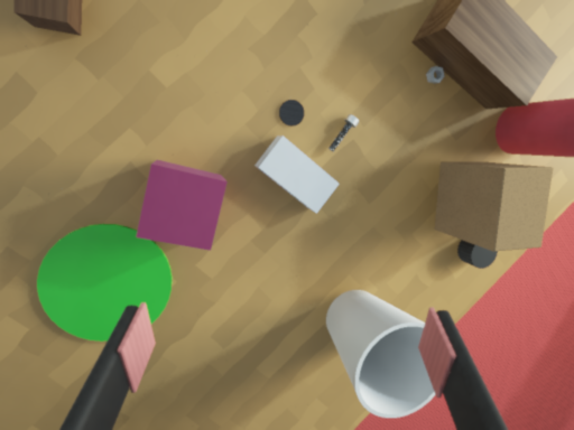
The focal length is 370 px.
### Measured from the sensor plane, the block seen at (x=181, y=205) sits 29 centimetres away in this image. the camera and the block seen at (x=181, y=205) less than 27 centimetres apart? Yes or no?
no

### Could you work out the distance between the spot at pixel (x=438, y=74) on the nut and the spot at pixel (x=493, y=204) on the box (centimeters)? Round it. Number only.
15

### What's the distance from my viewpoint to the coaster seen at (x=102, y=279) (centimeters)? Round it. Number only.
34

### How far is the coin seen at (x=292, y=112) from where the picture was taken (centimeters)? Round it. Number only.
35

